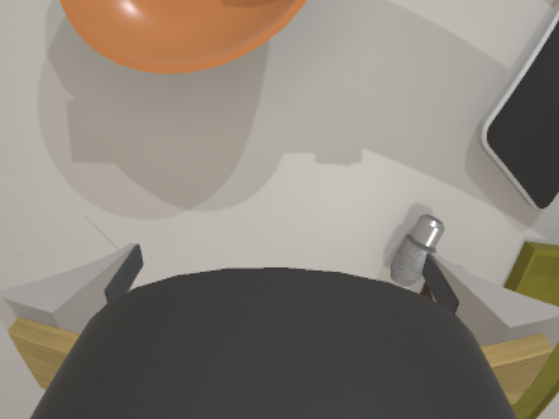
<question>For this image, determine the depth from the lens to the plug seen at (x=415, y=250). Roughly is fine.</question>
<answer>16 centimetres</answer>
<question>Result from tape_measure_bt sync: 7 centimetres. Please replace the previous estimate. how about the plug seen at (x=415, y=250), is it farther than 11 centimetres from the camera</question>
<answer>No</answer>
